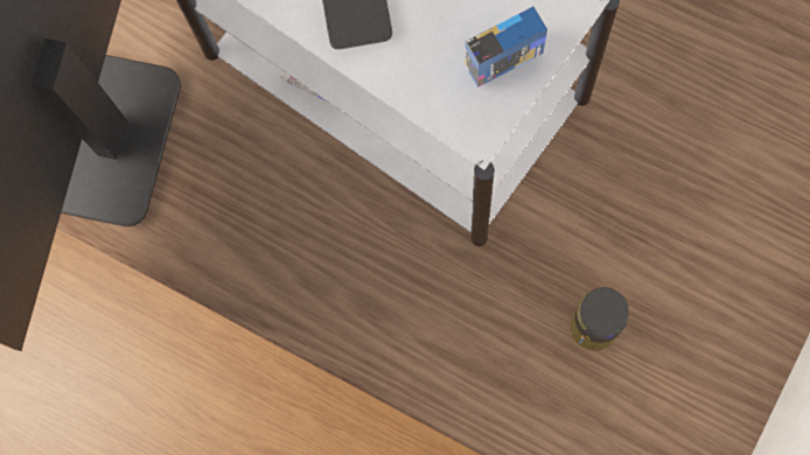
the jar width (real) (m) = 0.06
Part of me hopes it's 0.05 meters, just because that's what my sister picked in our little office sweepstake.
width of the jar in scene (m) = 0.06
